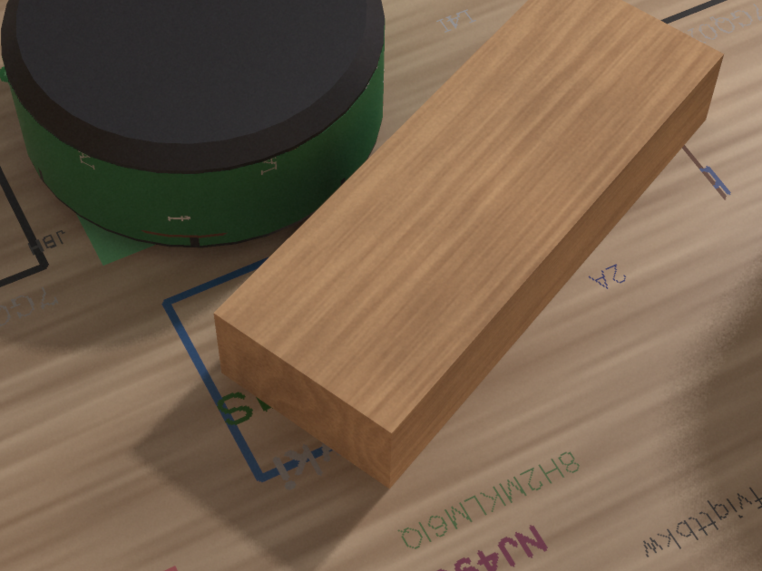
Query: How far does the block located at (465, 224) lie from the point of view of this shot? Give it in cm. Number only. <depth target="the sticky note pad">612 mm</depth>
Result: 32.9
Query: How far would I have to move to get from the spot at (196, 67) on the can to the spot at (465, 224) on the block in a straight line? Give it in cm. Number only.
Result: 6.7
